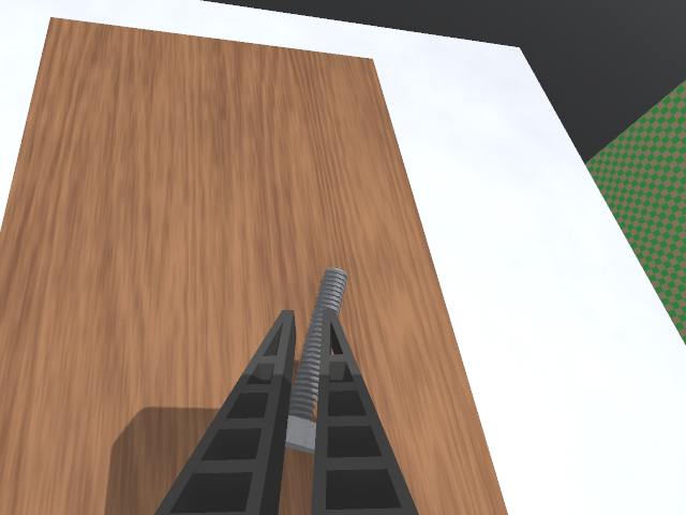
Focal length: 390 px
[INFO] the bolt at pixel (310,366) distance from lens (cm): 16.1
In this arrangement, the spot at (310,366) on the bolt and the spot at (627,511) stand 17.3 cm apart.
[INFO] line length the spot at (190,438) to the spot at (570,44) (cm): 283.5
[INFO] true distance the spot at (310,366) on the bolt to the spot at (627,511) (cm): 17.3
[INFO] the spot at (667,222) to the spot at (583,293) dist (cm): 36.9
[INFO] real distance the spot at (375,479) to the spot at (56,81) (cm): 26
